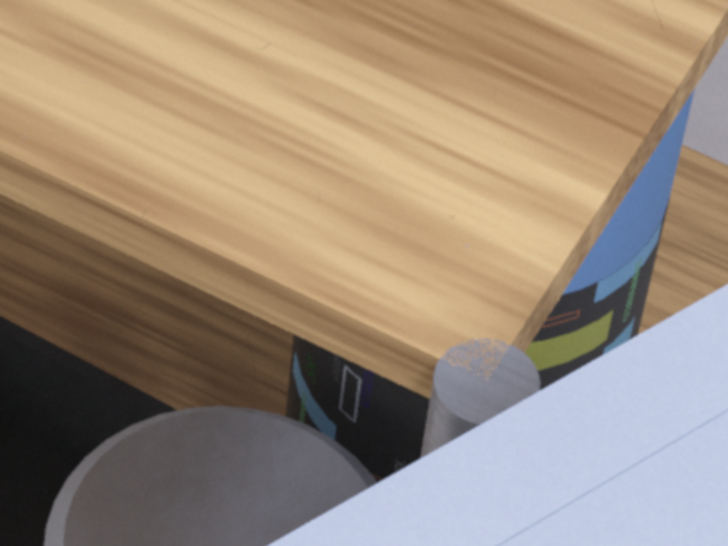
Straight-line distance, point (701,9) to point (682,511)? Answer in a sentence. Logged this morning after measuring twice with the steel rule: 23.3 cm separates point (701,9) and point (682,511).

Measured point to point, point (701,9) and point (682,511) are 23.3 cm apart.

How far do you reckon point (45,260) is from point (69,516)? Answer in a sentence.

The distance from point (45,260) to point (69,516) is 18.8 cm.

